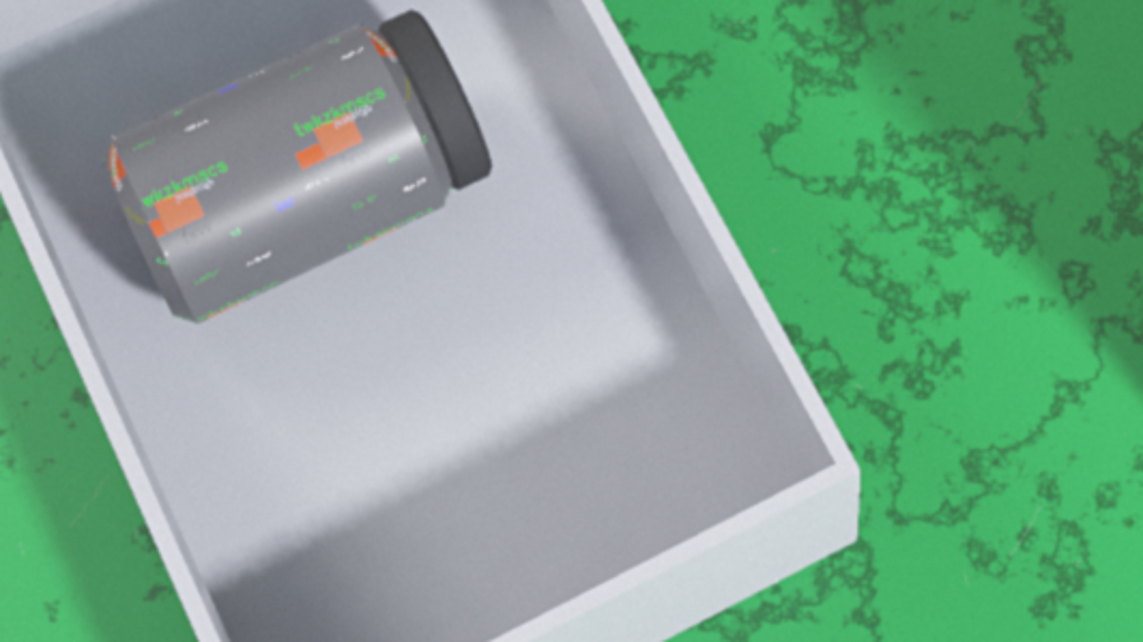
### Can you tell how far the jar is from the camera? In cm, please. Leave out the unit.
104.9

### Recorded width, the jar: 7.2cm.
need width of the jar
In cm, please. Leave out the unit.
7.2

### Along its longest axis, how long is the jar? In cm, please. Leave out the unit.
12.6

